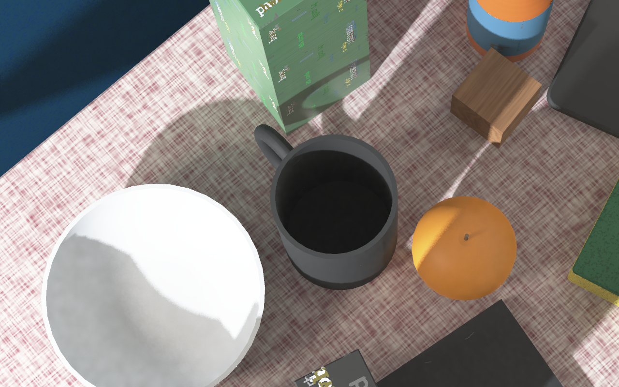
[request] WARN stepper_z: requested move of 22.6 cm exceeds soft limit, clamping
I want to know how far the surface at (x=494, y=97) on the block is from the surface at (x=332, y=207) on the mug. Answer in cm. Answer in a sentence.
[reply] From the surface at (x=494, y=97) on the block to the surface at (x=332, y=207) on the mug it is 12.9 cm.
